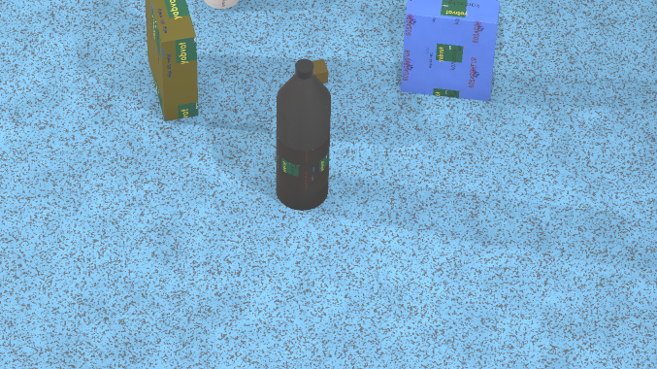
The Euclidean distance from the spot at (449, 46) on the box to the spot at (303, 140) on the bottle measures 0.36 m.
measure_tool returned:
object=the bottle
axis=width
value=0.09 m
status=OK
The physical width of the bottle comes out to 0.09 m.
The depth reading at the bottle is 4.18 m.
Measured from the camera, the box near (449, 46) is 4.41 m away.
